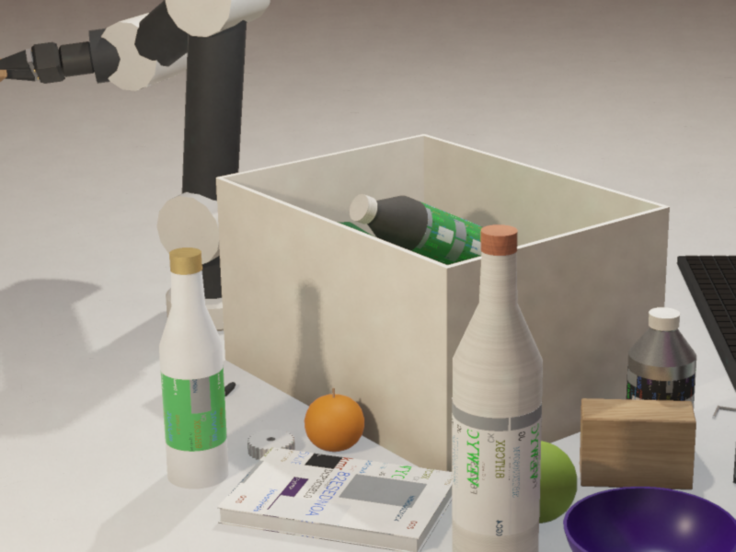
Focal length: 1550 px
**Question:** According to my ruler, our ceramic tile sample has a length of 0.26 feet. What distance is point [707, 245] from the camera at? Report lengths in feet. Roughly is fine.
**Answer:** 7 feet

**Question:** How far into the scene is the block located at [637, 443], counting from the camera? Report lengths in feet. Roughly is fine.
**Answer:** 5 feet

